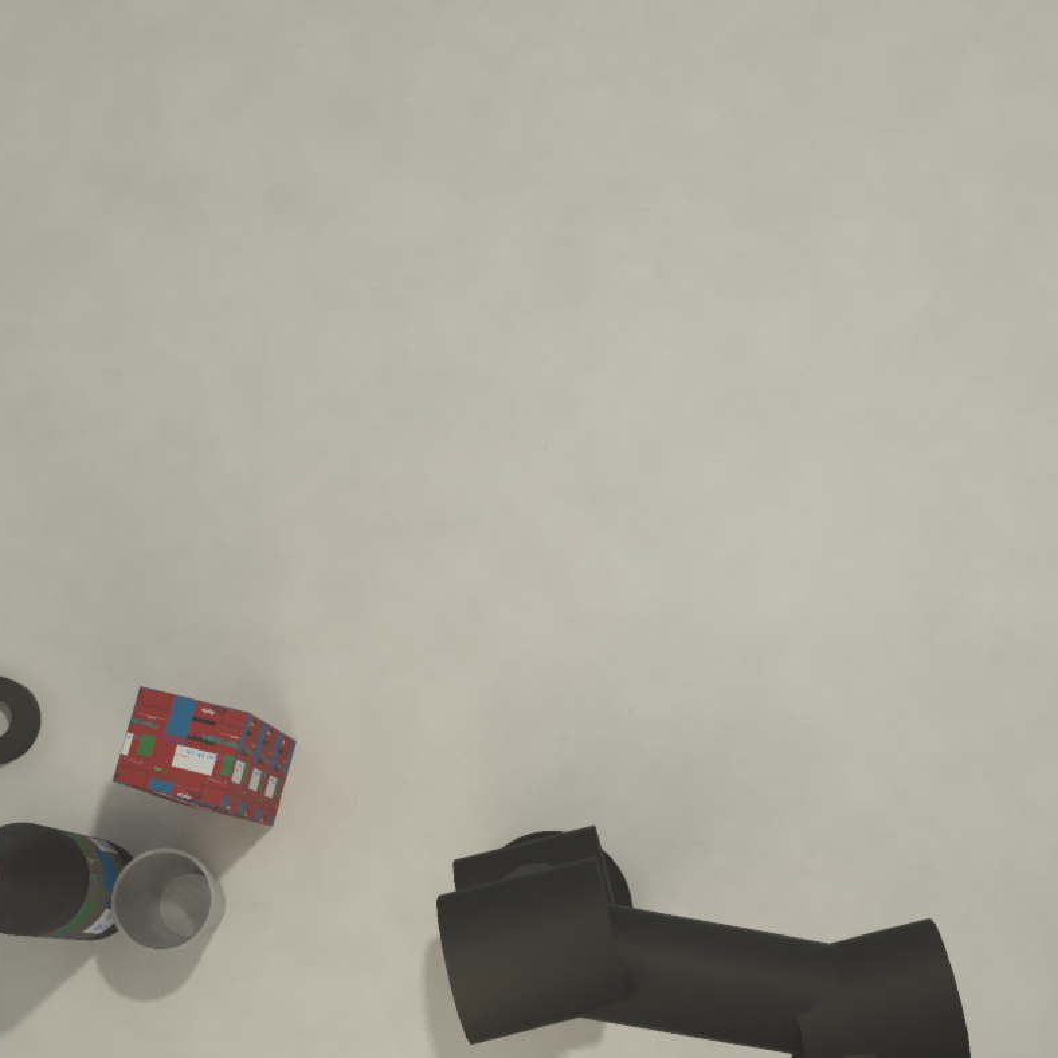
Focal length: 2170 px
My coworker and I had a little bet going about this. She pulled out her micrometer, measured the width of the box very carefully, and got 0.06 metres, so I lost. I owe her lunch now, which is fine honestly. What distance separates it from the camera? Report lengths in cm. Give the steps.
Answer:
True size ≈ 6.0 cm, as given
Edges: (192, 805), (219, 706)
Size in the image = √((219 - 192)² + (805 - 706)²) = 103 px
Distance = focal length · true size / size in the image = 2170 · 6.0 / 103 = 126.4 cm
